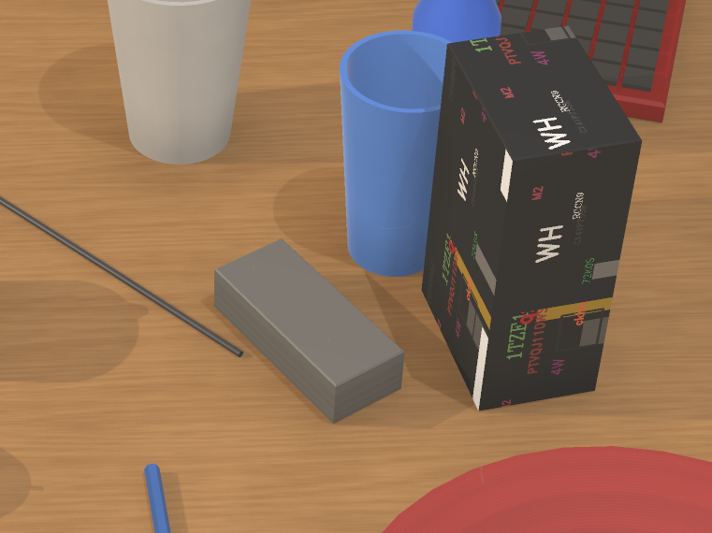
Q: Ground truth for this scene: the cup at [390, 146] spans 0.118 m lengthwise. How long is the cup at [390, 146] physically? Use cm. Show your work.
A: Physical size = 11.8 cm (your figure)
No estimate is needed, so the answer is 11.8 cm.
